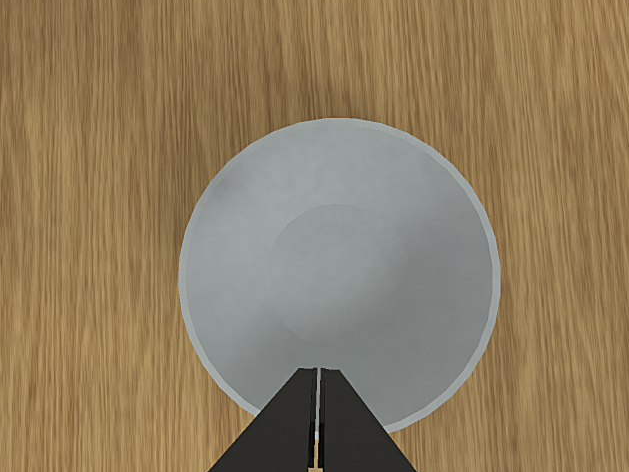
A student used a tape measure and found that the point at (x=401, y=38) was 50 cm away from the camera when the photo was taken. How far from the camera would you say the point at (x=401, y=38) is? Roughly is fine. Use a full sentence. The camera sees the point at (x=401, y=38) at a depth of 50 cm.
